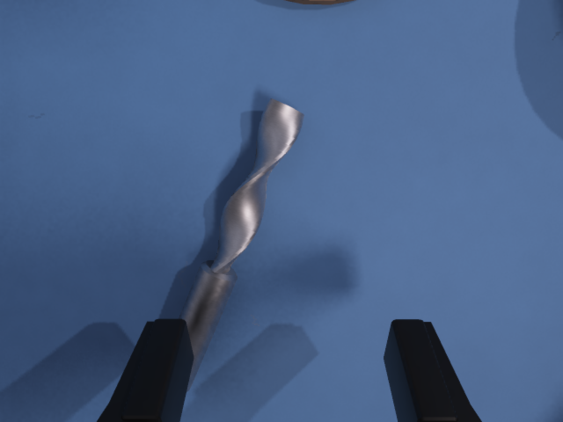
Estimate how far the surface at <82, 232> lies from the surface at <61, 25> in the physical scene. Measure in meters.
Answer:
0.062
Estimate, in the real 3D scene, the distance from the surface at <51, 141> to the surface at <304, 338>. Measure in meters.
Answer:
0.106
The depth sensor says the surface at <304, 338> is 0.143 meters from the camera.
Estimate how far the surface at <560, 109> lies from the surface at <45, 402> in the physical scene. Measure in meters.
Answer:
0.204
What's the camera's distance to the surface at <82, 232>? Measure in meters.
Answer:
0.129
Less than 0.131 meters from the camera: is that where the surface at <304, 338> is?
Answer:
No
